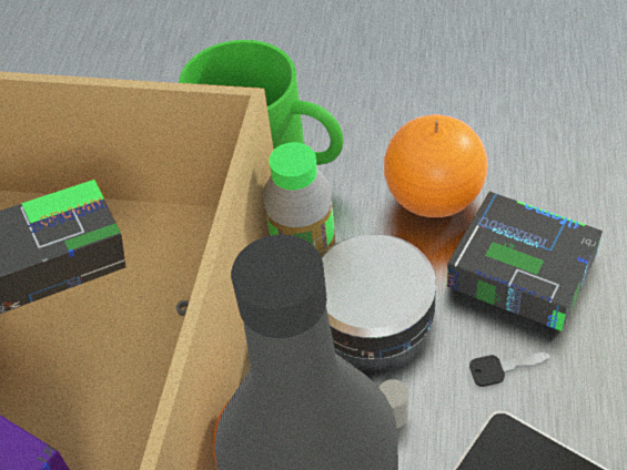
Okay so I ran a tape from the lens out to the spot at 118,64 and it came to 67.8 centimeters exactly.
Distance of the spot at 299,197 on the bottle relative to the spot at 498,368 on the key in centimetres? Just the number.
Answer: 13.7
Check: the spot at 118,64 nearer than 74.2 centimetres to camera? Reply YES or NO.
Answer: YES
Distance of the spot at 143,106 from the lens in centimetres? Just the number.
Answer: 52.7
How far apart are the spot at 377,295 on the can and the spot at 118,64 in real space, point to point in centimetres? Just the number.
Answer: 28.6
